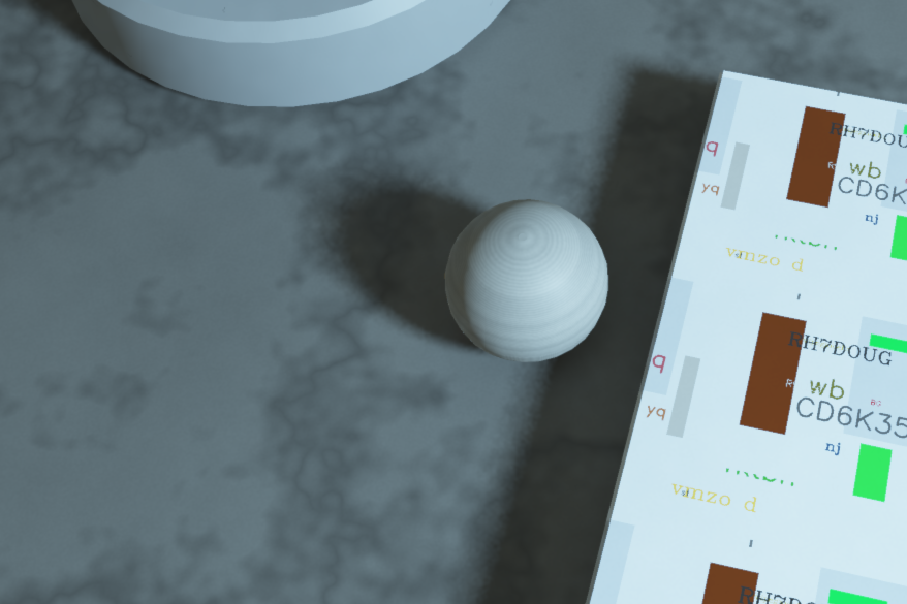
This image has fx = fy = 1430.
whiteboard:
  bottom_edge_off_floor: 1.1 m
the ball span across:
0.038 m
